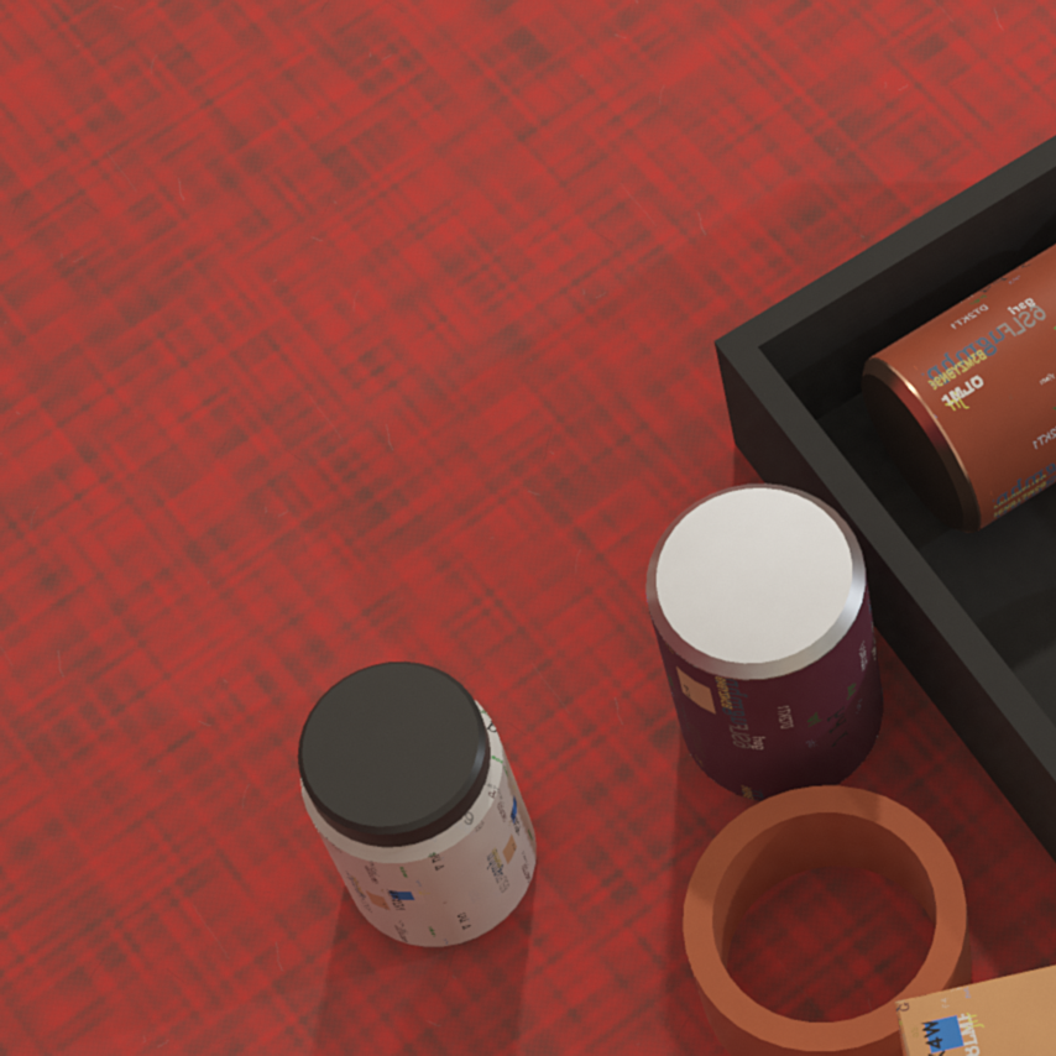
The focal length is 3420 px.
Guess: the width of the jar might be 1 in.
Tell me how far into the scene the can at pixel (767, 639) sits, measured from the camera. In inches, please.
44.7 in
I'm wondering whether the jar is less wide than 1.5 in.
no
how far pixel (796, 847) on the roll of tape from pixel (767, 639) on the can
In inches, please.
3.8 in
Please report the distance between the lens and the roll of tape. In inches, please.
47 in
